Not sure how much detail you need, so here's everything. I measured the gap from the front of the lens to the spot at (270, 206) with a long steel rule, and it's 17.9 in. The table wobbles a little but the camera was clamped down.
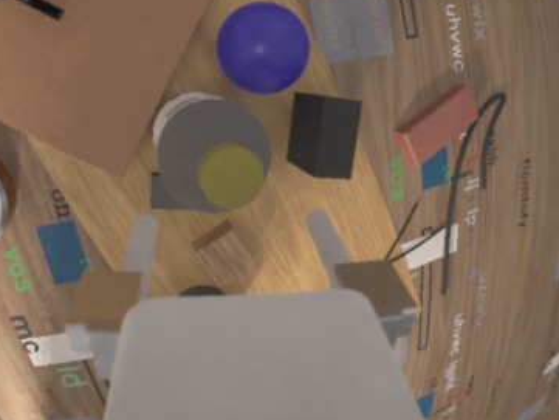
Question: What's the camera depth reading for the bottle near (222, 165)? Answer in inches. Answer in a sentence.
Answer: In camera coordinates, the bottle near (222, 165) has a depth of 9 in.

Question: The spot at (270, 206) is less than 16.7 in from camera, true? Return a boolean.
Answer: false

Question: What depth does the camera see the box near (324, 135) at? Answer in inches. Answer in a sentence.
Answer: The distance from the camera to the box near (324, 135) is 14.4 in.

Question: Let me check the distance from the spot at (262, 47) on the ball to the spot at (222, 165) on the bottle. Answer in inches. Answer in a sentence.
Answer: Between the spot at (262, 47) on the ball and the spot at (222, 165) on the bottle, the distance is 5.4 in.

